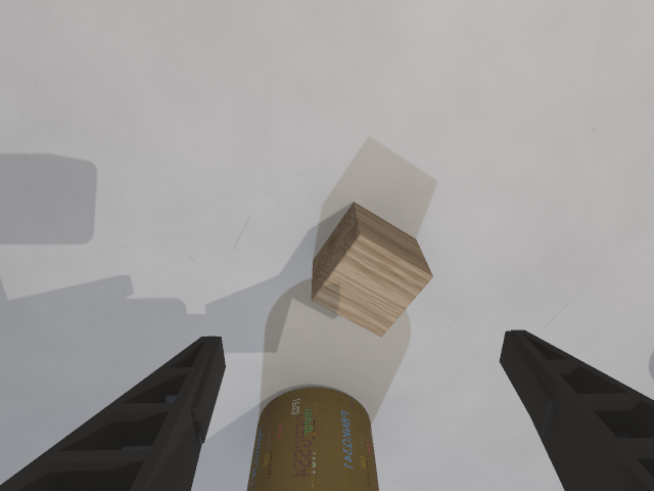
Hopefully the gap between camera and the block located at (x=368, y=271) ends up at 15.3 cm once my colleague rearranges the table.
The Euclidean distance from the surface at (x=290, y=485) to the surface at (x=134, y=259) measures 14 cm.
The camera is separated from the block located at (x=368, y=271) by 18.8 cm.
